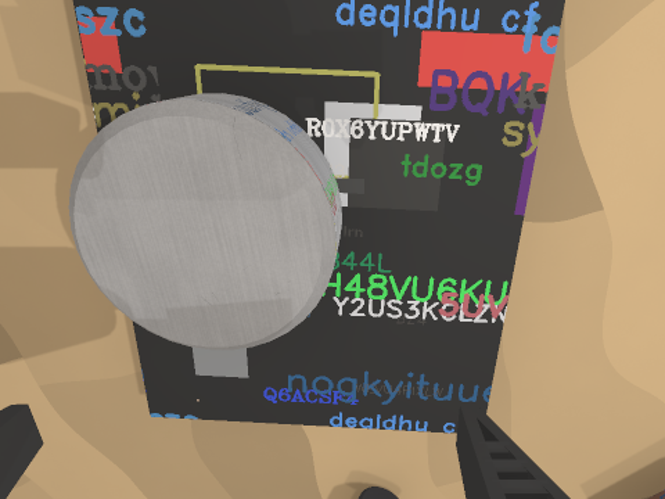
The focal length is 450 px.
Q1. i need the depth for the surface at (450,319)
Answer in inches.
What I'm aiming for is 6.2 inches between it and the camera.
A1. 7.3 inches

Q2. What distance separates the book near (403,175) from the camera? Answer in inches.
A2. 6.4 inches

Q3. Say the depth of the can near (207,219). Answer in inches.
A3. 5.5 inches

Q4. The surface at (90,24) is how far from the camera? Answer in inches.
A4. 6.1 inches

